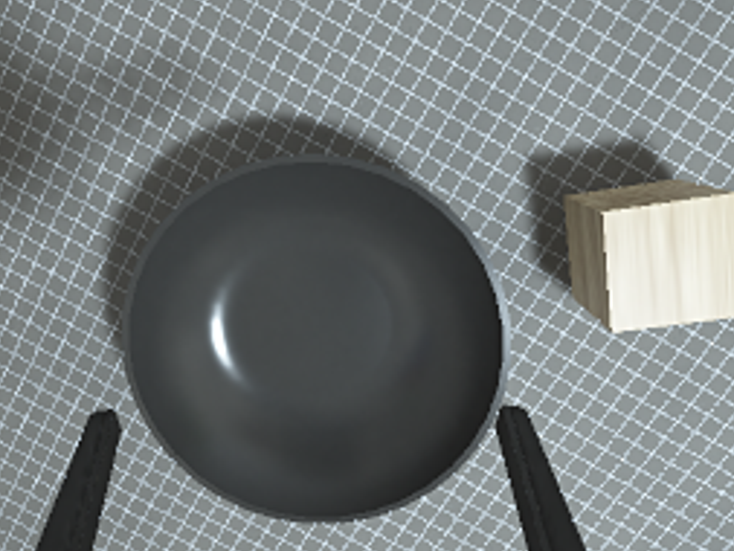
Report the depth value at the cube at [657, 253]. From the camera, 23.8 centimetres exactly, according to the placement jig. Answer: 23.8 centimetres
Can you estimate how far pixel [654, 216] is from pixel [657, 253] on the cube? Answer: about 1.3 centimetres
